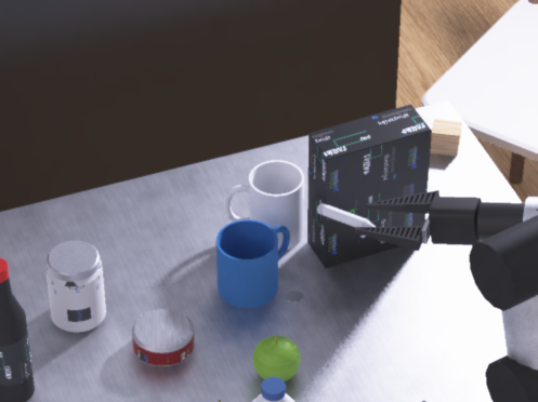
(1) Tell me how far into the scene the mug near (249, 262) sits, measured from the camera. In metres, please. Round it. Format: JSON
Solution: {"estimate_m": 2.8}
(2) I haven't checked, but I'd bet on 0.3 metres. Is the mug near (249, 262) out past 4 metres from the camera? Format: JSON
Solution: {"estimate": false}
